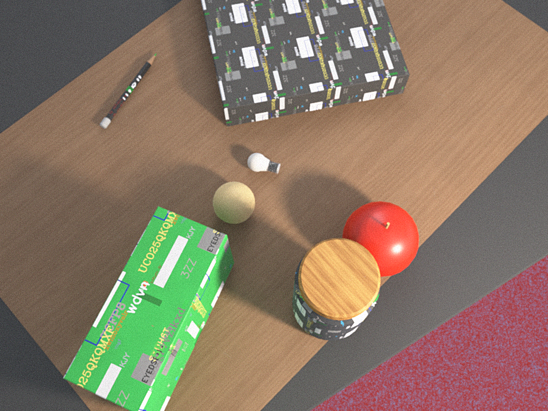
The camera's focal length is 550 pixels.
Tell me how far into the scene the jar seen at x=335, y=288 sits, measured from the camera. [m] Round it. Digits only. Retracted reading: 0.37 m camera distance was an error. 0.44
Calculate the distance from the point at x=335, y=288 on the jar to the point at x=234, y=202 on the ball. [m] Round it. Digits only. 0.15
